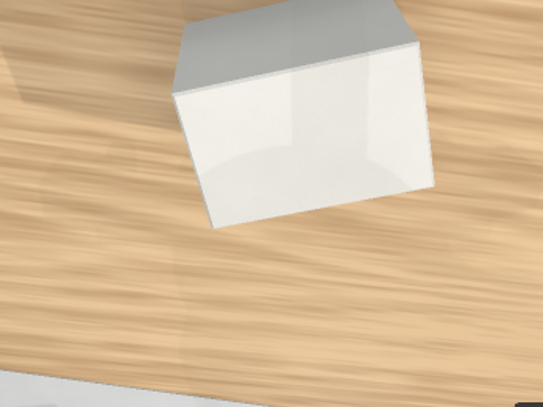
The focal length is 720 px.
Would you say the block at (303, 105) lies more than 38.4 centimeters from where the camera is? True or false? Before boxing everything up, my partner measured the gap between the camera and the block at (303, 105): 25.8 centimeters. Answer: false
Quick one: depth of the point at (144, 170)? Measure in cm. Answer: 36.2 centimeters
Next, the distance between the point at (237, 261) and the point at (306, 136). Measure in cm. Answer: 14.5 centimeters
